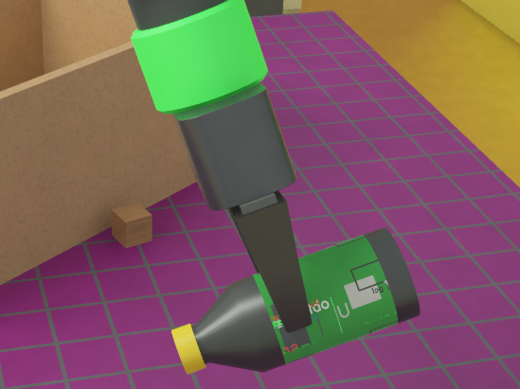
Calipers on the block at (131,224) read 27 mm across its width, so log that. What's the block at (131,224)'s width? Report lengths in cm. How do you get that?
Real size ≈ 2.7 cm (your figure)
No estimate is needed, so the answer is 2.7 cm.
